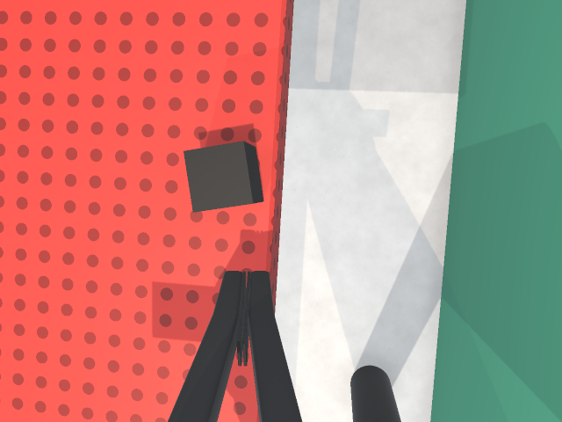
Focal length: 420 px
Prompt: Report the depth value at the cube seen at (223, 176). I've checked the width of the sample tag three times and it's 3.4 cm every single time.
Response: 17 cm

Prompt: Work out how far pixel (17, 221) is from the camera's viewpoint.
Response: 21.2 cm

